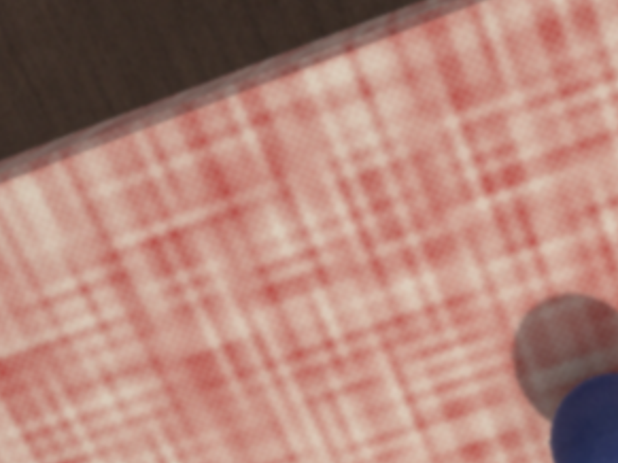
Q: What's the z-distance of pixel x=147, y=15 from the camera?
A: 109.6 cm
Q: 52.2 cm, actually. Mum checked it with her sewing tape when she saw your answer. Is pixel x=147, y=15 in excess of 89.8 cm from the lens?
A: No
